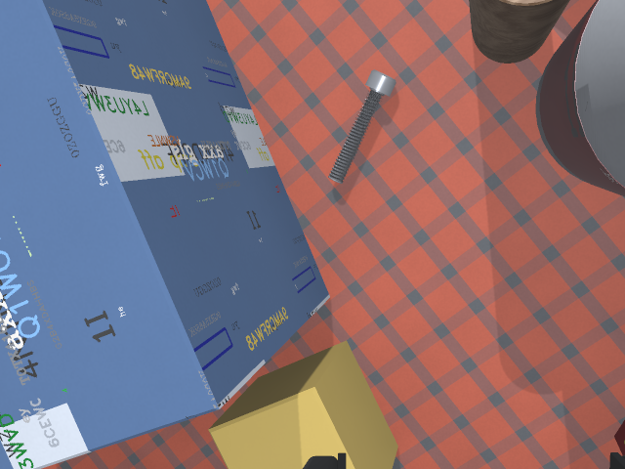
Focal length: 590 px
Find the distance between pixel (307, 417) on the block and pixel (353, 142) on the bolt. about 9.3 centimetres
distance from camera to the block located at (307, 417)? about 18.2 centimetres
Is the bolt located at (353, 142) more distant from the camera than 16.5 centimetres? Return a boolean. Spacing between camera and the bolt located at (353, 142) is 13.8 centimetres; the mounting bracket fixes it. false
